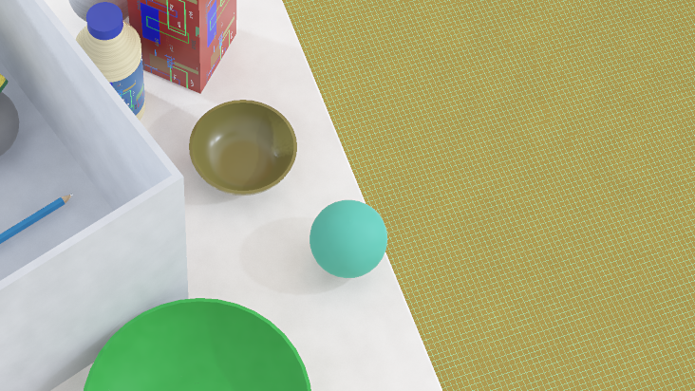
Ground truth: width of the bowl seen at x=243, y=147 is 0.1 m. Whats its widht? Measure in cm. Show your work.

Actual size ≈ 10.0 cm (your figure)
Answer: 10.0 cm
